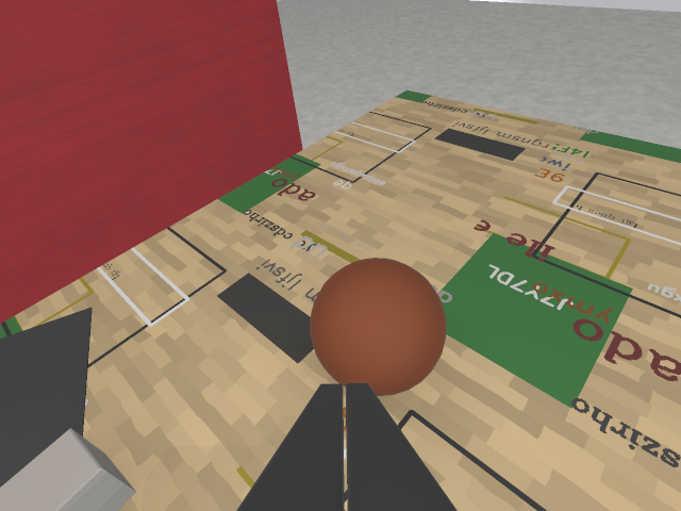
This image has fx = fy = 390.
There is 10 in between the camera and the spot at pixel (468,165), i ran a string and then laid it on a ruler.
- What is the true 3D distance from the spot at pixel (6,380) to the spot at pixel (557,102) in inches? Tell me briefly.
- Straight line: 67.8 in.
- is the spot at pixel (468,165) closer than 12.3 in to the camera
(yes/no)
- yes
